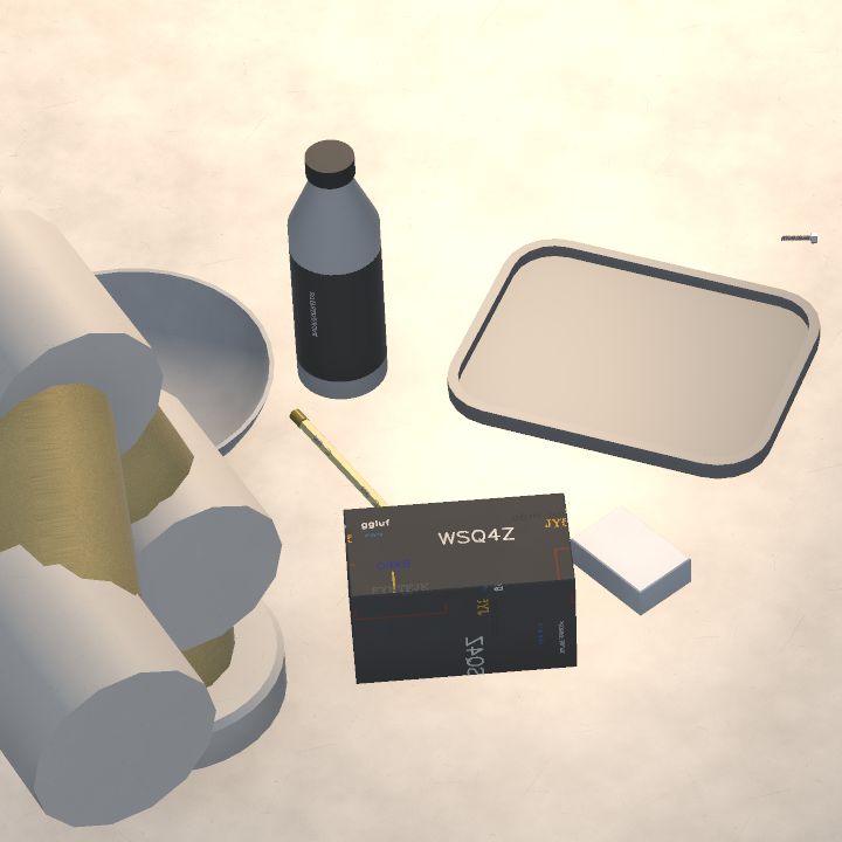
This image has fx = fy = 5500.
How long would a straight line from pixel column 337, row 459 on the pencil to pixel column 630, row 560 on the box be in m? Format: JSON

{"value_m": 0.21}

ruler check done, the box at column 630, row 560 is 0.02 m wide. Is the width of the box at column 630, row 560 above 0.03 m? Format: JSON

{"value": false}

